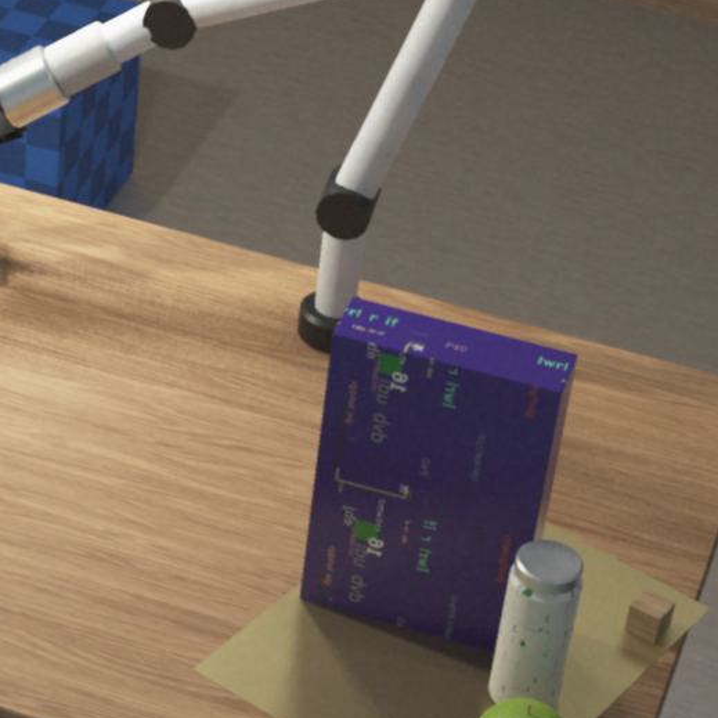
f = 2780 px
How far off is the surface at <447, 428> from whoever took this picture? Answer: 7.4 ft.
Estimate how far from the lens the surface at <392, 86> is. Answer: I'd say 8.3 ft.
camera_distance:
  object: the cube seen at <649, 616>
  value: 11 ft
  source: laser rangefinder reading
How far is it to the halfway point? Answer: That would be 5.5 ft.
